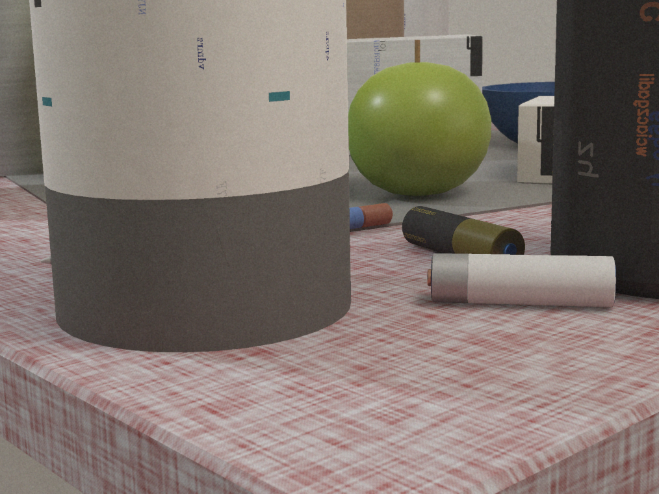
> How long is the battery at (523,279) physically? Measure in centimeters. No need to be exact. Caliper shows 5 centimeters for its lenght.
5 centimeters
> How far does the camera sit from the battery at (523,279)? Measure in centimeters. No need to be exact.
27 centimeters
